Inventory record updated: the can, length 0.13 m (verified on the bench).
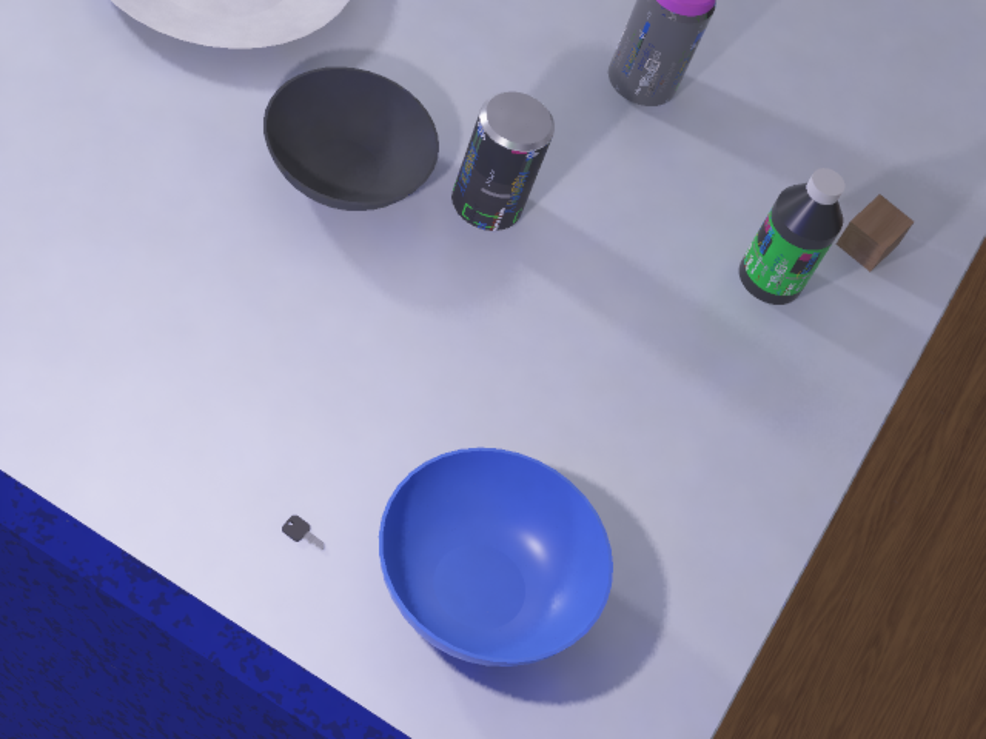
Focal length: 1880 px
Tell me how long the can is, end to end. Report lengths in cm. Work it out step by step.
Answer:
Actual size = 13.0 cm (given)
So the length is 13.0 cm.
